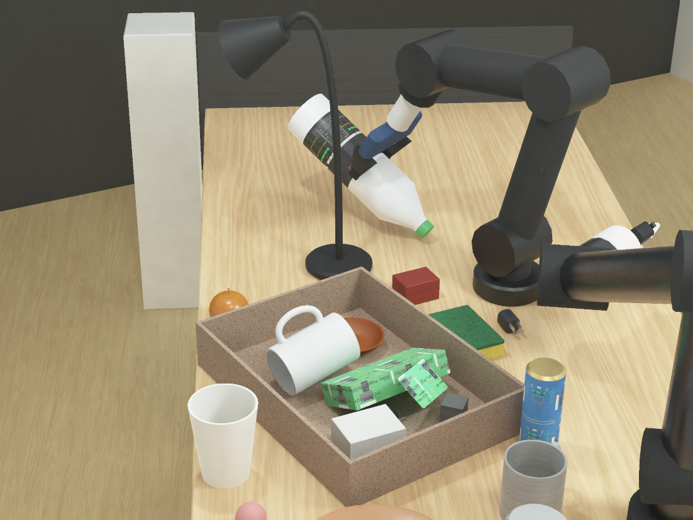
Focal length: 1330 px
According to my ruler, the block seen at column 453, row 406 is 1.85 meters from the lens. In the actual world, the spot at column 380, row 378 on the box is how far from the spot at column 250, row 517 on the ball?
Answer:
0.31 meters.
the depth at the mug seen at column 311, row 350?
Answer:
1.89 meters.
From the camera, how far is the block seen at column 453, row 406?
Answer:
1.85 meters.
